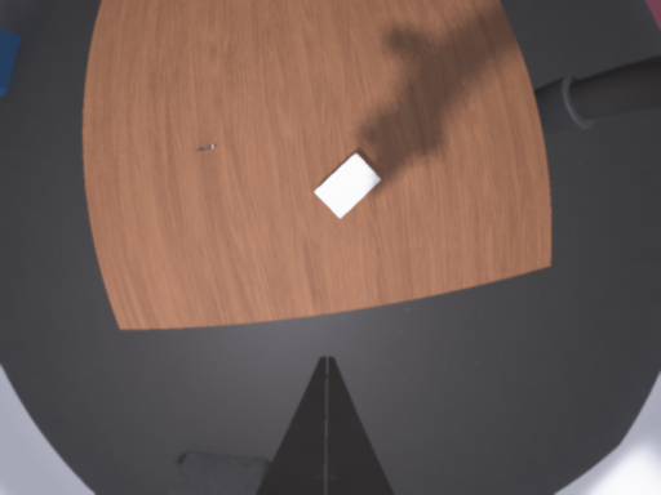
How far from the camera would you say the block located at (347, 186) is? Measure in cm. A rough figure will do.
Approx. 27 cm.
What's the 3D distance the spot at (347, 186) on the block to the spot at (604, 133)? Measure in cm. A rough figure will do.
Approx. 177 cm.
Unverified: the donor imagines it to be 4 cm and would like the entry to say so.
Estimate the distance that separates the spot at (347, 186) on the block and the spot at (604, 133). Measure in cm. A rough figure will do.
Approx. 177 cm.
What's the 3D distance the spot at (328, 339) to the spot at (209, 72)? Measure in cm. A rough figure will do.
Approx. 100 cm.
